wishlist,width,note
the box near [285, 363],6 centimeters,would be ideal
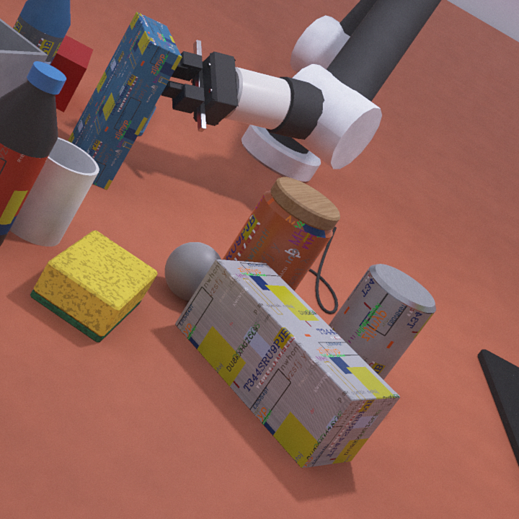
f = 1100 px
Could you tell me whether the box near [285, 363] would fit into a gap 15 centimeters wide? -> yep
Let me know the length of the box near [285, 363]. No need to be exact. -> approx. 20 centimeters
